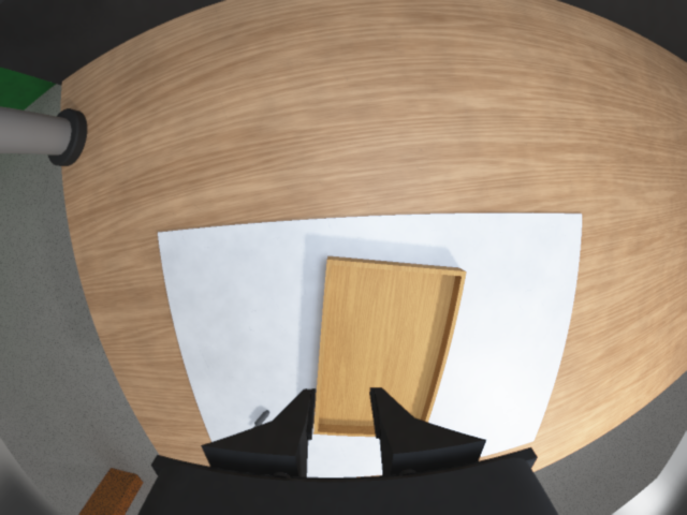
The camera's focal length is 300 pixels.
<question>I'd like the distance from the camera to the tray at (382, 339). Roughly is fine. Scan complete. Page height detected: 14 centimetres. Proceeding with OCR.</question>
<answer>37 centimetres.</answer>
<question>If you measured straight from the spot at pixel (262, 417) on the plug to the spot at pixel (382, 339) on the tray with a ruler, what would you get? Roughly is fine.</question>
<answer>21 centimetres.</answer>
